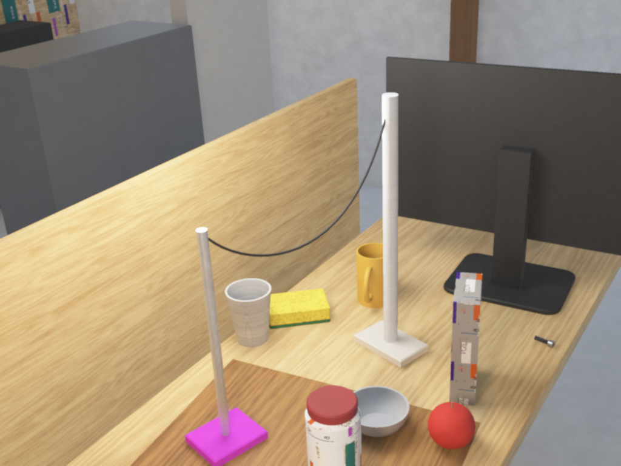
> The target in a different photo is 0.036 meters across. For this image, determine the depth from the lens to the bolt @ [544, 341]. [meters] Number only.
1.265
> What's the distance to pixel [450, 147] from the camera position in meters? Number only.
1.4
